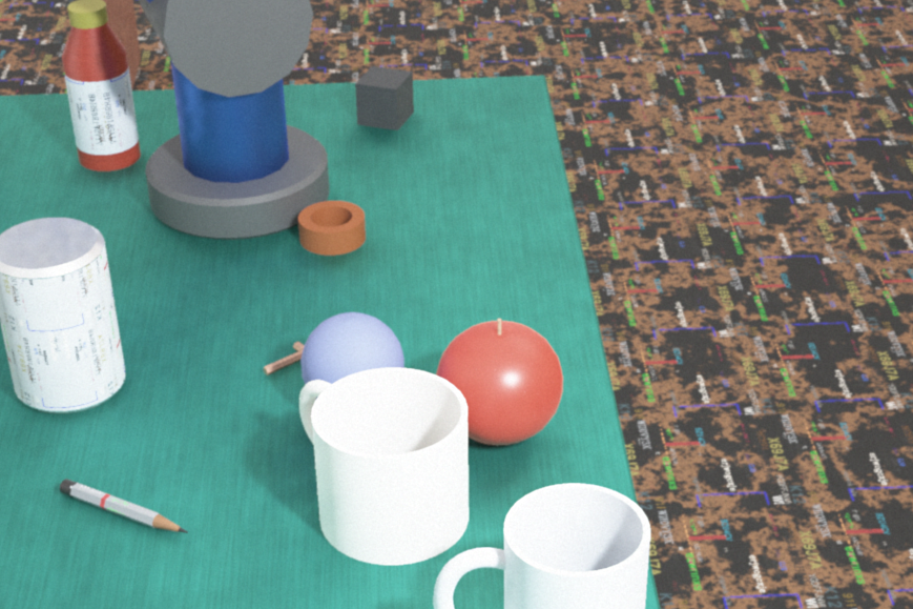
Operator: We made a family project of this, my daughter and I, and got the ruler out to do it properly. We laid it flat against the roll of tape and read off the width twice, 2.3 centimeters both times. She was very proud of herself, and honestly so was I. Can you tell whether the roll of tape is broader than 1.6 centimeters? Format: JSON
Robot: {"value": true}
